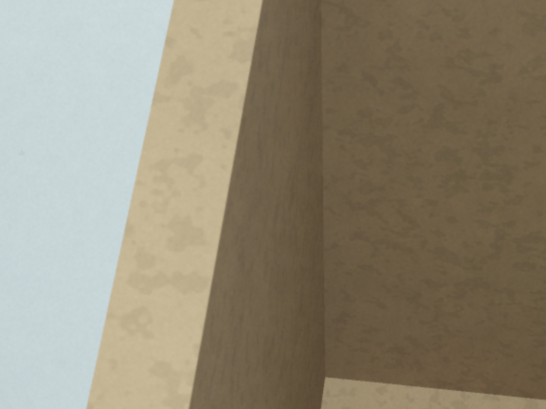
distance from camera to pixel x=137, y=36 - 53.9 centimeters
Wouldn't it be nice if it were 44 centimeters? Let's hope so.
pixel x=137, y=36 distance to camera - 53.9 centimeters
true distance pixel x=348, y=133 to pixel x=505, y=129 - 3.2 centimeters
